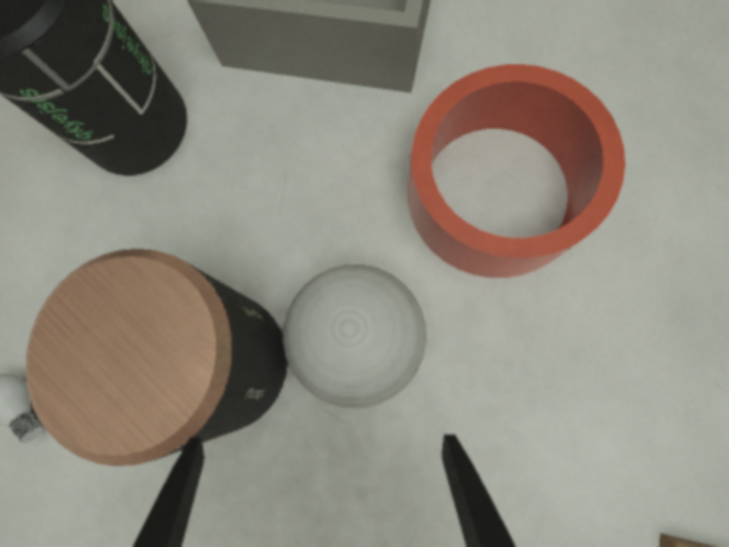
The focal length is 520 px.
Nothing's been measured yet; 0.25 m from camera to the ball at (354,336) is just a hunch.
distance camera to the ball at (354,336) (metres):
0.21
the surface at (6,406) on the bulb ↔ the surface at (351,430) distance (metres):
0.178
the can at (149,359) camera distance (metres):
0.168
